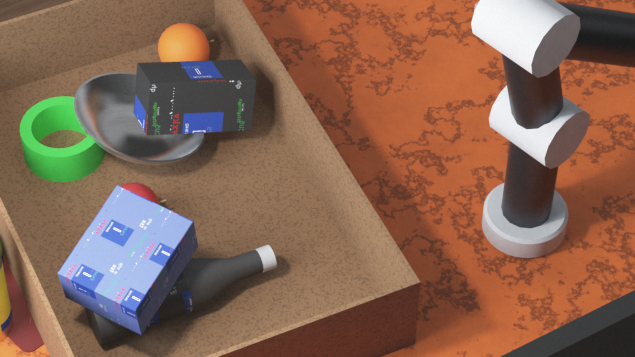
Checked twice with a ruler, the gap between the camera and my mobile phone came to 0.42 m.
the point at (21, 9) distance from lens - 3.45 m
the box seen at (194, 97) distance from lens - 2.31 m
